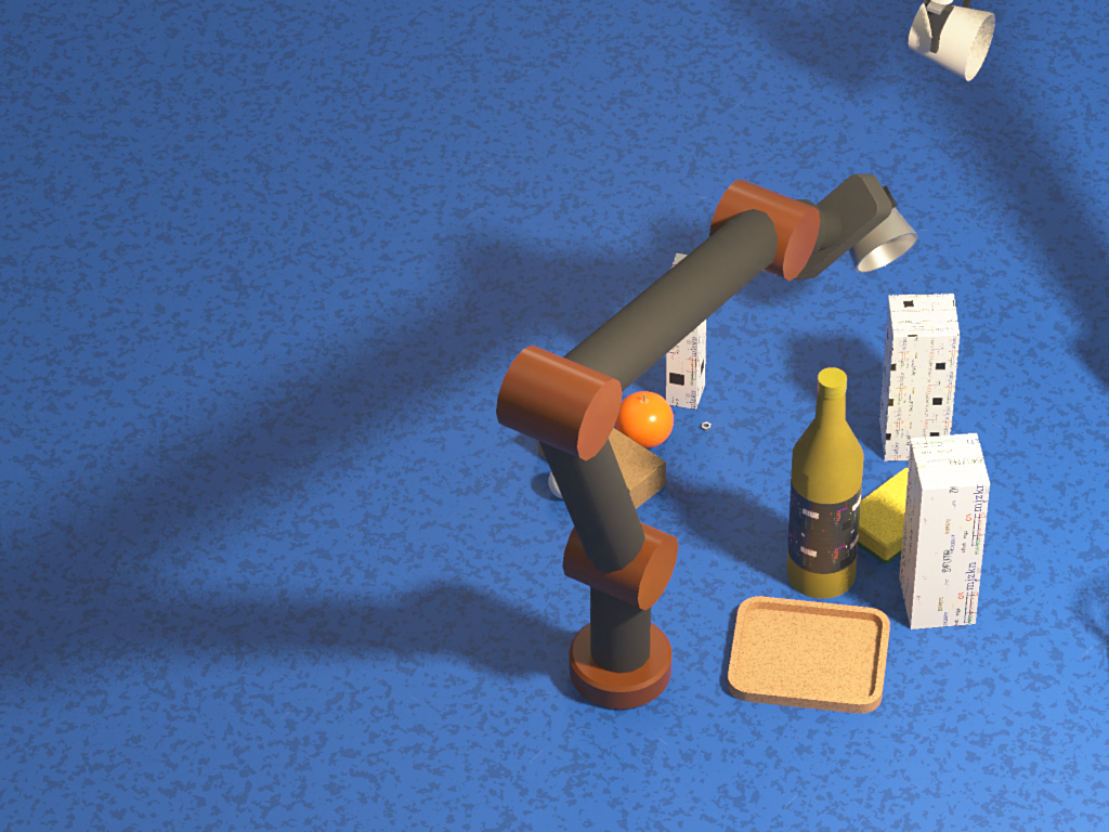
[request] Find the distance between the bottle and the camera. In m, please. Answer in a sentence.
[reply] The camera sees the bottle at a depth of 3.89 meters.
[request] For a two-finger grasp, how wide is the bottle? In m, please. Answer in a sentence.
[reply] The bottle has a width of 0.07 meters.
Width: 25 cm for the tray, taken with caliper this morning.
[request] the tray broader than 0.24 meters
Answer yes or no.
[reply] Yes.
